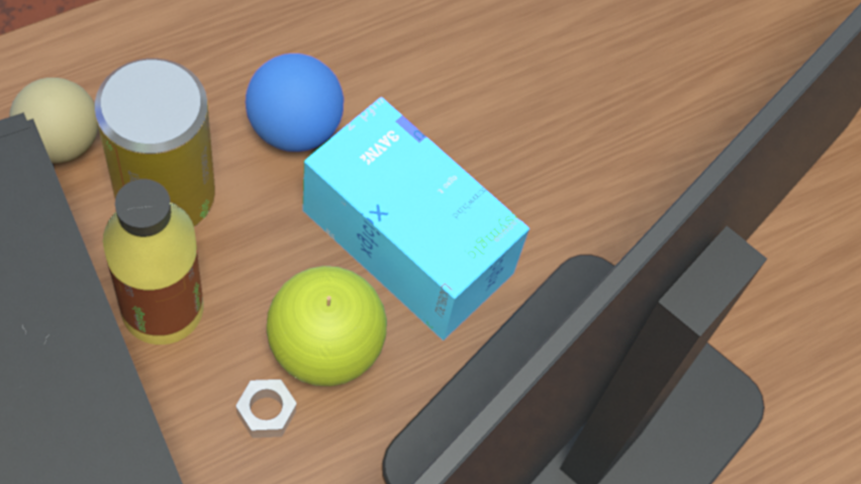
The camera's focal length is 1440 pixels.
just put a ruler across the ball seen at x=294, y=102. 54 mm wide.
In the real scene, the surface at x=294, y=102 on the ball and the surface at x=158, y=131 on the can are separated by 98 mm, point to point.
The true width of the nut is 30 mm.
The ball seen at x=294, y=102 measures 54 mm across.
